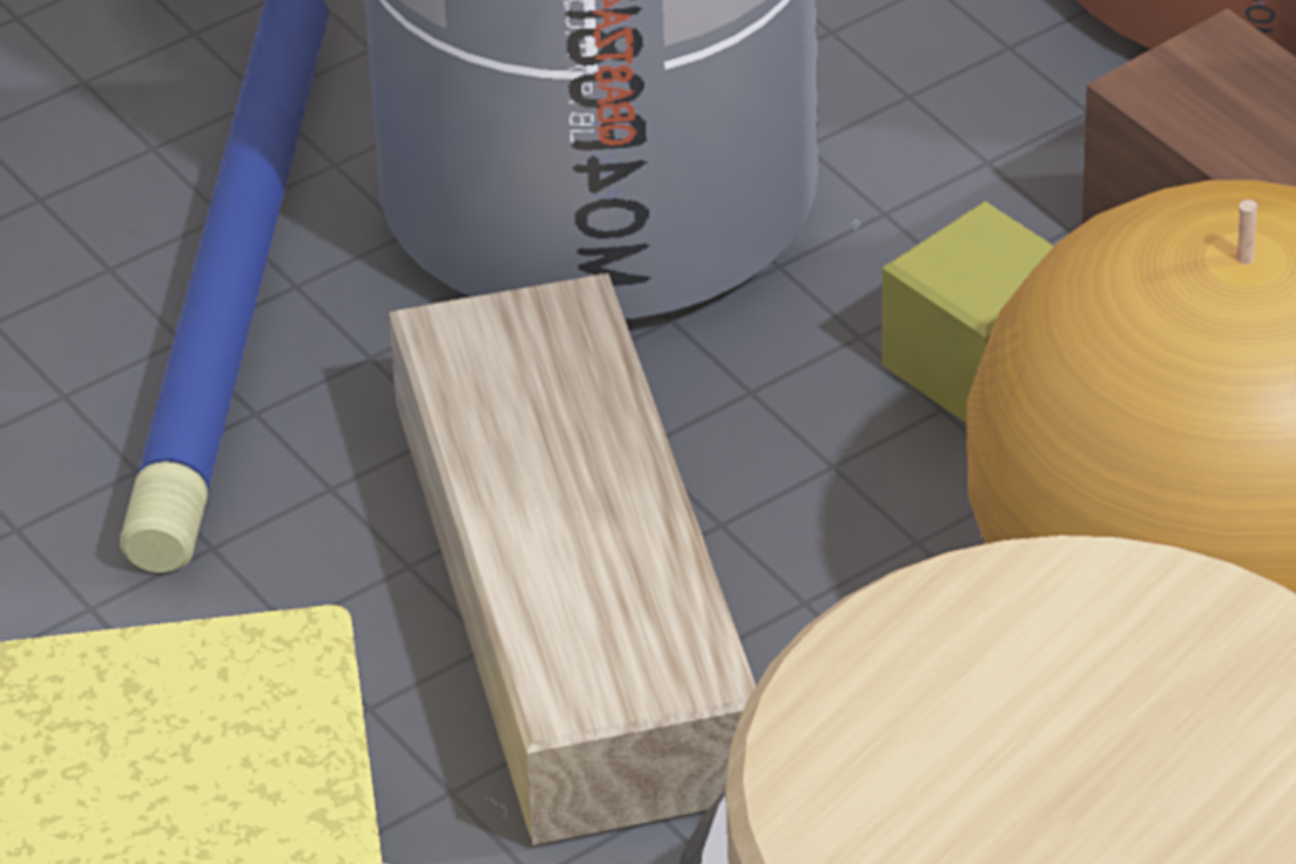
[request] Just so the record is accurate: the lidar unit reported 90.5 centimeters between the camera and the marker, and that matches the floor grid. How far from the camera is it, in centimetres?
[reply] That's given as 90.5 centimeters.
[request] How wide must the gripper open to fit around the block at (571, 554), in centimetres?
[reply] 3.8 centimeters wide.
